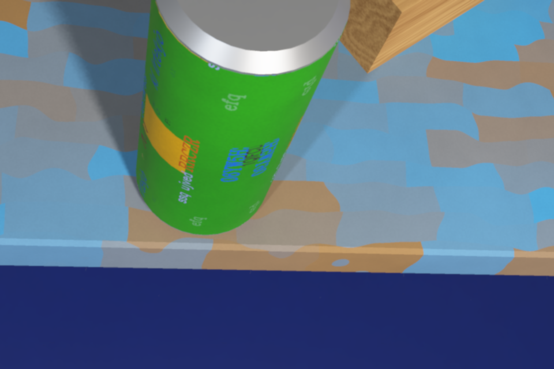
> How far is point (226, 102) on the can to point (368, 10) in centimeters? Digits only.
14
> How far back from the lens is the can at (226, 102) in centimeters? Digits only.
23
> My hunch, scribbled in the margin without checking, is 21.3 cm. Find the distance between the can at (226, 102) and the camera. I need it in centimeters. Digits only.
23
